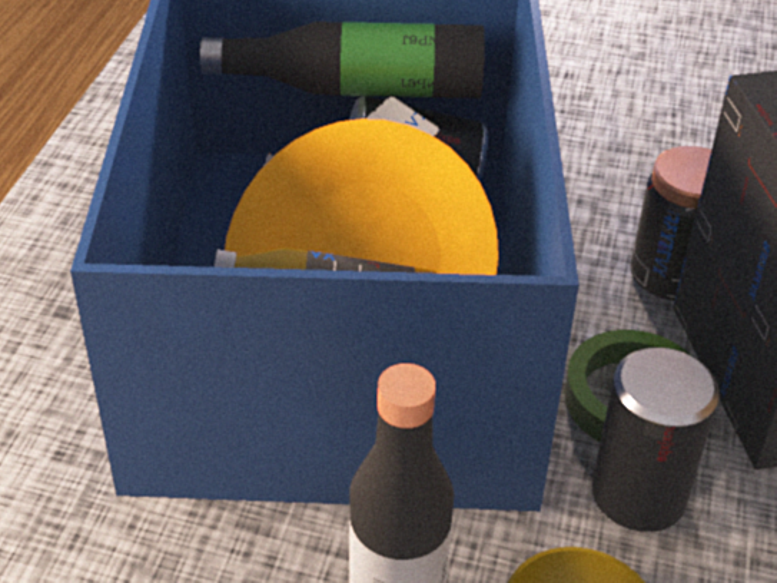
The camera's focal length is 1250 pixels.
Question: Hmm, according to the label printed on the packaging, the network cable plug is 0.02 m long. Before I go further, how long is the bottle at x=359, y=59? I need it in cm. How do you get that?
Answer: Distance from the camera: about 101.7 cm
Opposite edges: (200, 55), (482, 61)
Size in the image = sqrt((482 - 200)^2 + (61 - 55)^2) = 282 px
True size = distance from the camera * size in the image / focal length = 101.7 * 282 / 1250 = 22.9 cm
